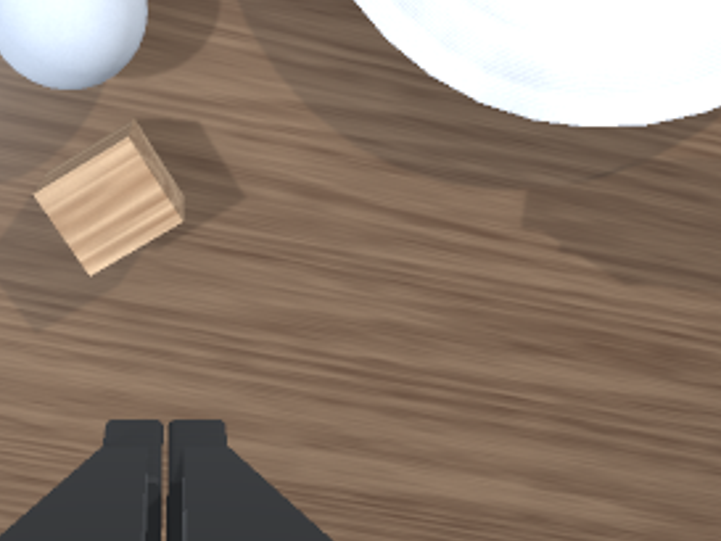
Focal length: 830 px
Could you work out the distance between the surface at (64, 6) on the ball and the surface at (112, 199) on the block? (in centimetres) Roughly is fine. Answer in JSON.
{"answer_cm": 6}
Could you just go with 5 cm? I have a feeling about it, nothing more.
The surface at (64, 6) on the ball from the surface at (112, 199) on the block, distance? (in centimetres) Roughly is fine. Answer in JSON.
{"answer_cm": 6}
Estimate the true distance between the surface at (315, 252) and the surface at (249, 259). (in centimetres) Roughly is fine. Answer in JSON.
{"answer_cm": 2}
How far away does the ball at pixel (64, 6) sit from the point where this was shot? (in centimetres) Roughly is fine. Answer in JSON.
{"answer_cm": 18}
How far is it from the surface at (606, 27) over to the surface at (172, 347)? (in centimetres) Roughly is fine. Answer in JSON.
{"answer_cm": 16}
